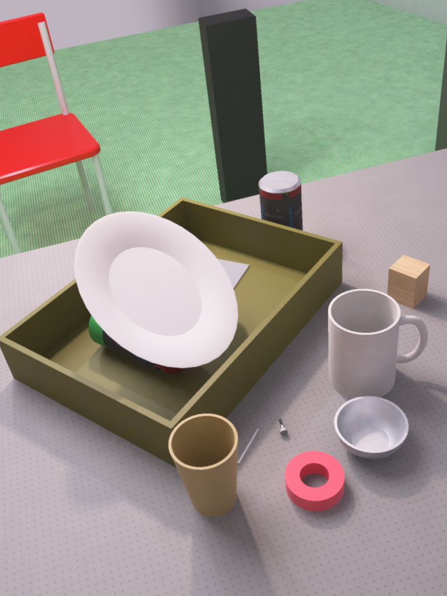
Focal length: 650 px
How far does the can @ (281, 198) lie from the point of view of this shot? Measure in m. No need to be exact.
Looks like 1 metre.

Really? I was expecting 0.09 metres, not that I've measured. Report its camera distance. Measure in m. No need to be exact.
It's about 1 metre away.

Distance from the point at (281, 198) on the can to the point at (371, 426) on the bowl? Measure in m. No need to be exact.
About 0.39 metres.

